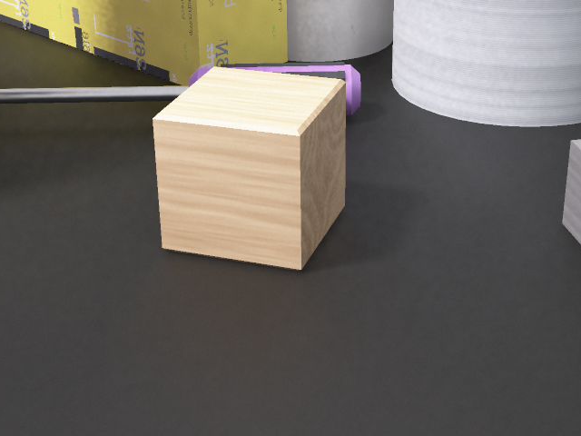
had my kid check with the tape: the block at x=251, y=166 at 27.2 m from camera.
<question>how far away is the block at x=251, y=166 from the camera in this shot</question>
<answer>I think there's been a mix-up: it looks like 27.2 centimeters, not 27.2 m.</answer>
